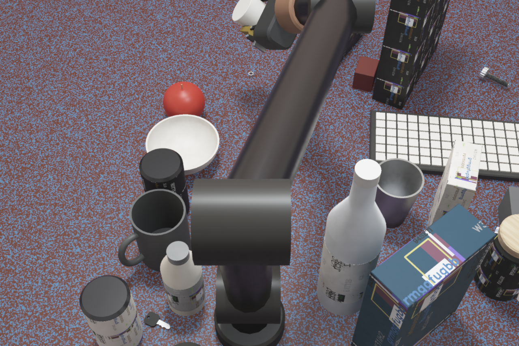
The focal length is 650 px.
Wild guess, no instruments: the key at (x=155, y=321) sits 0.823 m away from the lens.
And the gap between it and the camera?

Its depth is about 0.949 m.

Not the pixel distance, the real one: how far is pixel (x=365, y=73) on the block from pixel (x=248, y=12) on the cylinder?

Around 0.271 m.

